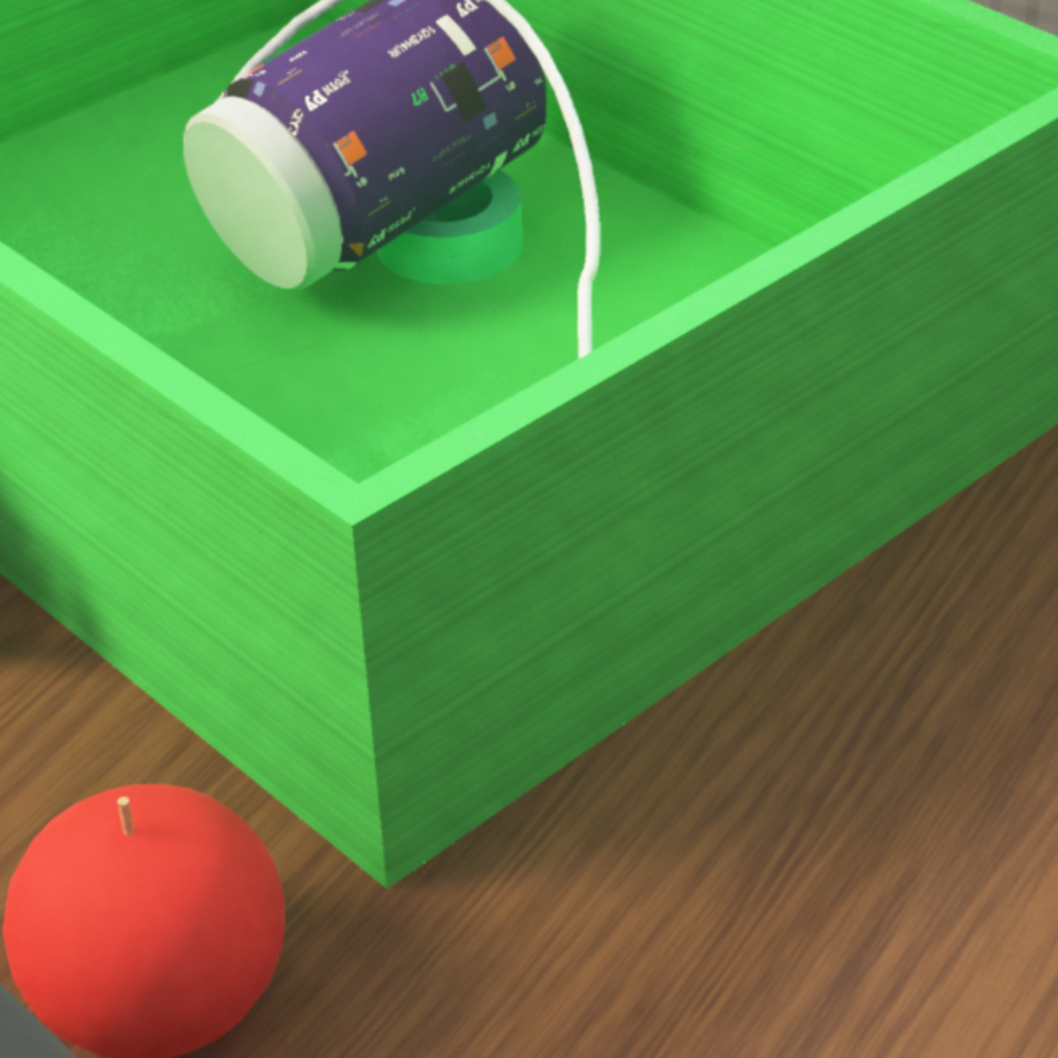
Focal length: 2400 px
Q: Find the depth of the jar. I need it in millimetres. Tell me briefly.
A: About 766 millimetres.
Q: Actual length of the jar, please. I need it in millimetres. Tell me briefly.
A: close to 120 millimetres
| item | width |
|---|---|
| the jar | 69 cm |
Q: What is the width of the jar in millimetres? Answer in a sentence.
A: 69 cm can't be right. It looks like about 69 millimetres.
